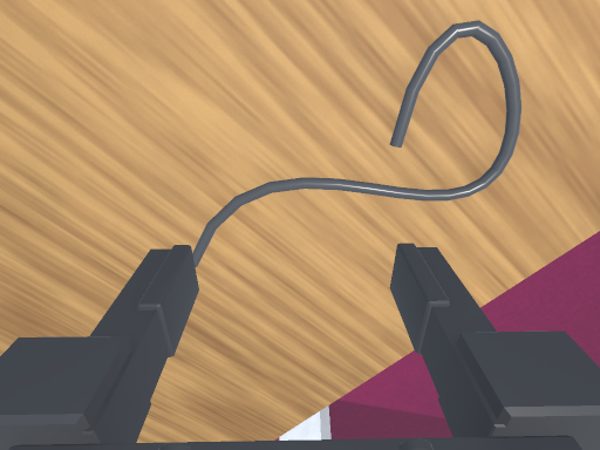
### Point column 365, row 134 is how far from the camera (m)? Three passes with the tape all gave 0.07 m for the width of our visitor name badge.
Approximately 0.178 m

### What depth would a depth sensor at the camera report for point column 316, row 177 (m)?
Approximately 0.19 m

